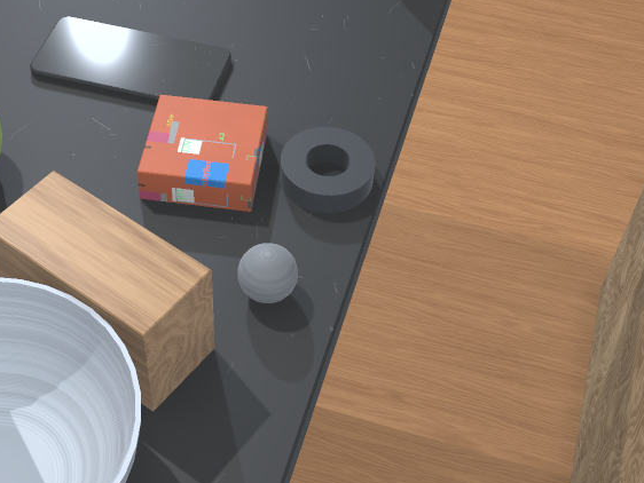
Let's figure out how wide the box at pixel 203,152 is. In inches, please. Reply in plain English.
roughly 3.3 inches
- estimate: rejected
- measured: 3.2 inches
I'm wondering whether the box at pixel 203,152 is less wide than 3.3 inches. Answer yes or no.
Yes.
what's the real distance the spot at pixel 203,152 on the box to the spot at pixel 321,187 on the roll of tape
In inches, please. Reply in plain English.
I get 3.3 inches.
